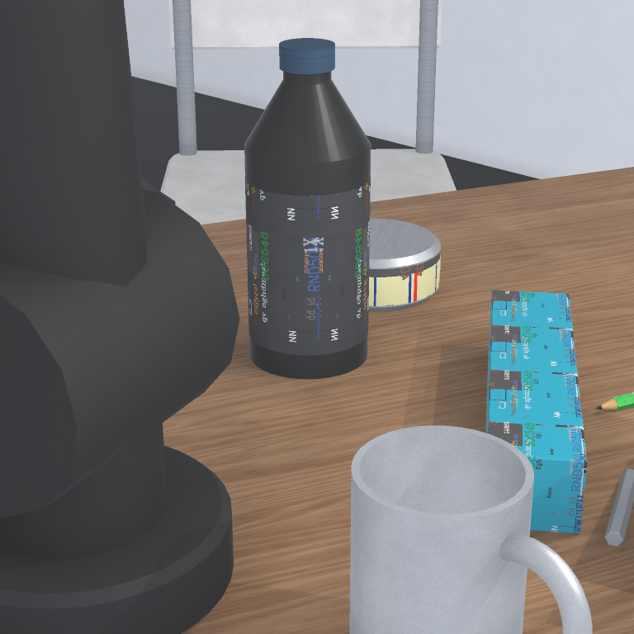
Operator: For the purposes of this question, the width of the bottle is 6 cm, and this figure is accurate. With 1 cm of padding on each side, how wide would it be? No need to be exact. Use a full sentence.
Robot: Going by the figure you gave, it's 8 cm.
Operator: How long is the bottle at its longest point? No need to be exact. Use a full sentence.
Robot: The true length of the bottle, not its pixel size, is 17 cm.
